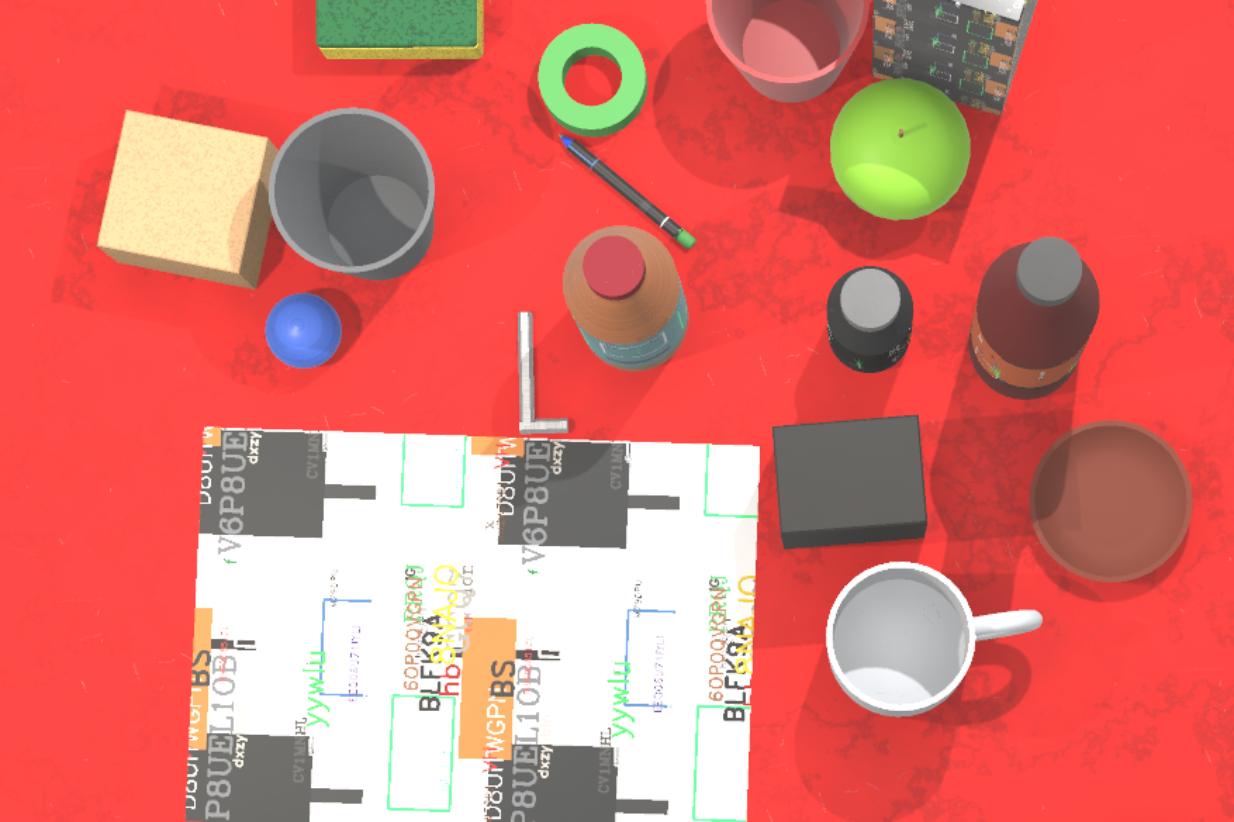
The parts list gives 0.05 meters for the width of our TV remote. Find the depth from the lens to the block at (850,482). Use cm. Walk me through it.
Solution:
Real span ≈ 7.5 cm
Edge pixels: (776, 488), (924, 476)
Apparent span = √((924 - 776)² + (488 - 476)²) = 148 px
Focal length ≈ 3350 px
Depth = focal length × real span / apparent span = 3350 × 7.5 / 148 = 169.8 cm
